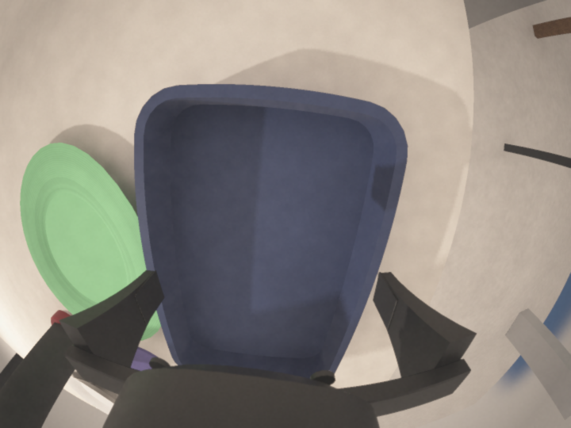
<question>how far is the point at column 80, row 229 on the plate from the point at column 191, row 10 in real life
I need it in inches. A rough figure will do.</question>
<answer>8</answer>
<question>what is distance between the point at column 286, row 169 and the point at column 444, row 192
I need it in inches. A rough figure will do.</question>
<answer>5</answer>
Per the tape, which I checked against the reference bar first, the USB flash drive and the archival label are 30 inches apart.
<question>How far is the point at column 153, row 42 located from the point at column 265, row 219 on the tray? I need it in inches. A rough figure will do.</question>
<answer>6</answer>
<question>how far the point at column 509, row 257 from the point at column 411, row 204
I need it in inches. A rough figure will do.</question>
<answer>83</answer>
